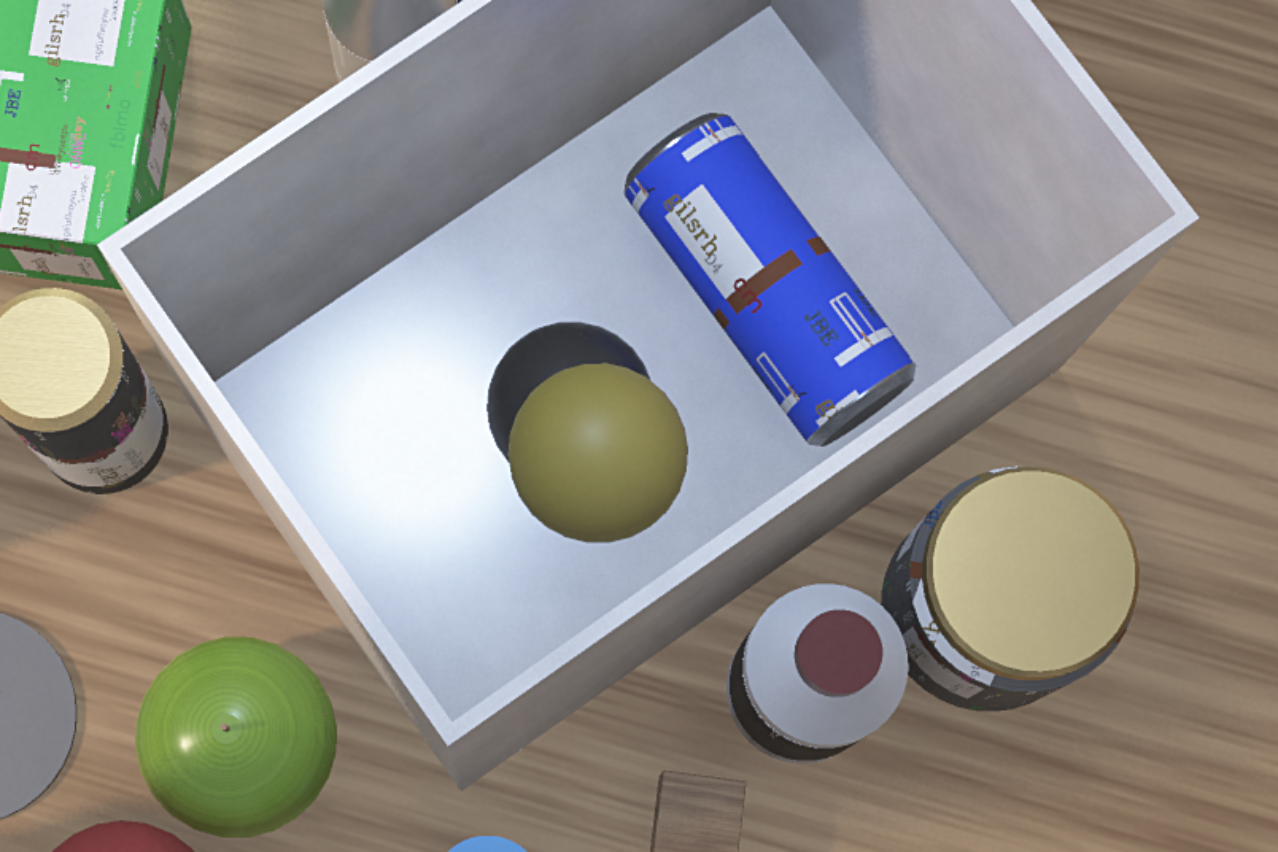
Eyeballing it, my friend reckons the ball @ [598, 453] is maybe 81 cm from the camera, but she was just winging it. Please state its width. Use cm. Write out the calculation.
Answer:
Depth ≈ 94.7 cm
Opposite edges: (509, 453), (687, 453)
Apparent size = 687 − 509 = 178 px
Focal length ≈ 2590 px
Physical size = depth × apparent size / focal length = 94.7 × 178 / 2590 = 6.5 cm
